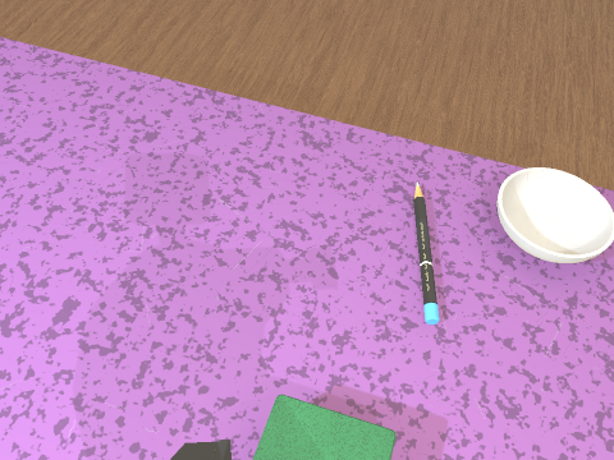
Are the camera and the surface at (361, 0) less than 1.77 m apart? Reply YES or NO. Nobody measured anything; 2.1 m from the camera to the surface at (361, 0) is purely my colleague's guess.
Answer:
NO
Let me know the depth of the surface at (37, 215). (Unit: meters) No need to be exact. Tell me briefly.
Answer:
About 0.48 m.
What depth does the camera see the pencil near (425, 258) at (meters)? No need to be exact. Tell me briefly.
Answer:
0.46 m from the camera.
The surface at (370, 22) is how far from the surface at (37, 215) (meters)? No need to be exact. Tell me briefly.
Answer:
approx 2.12 m
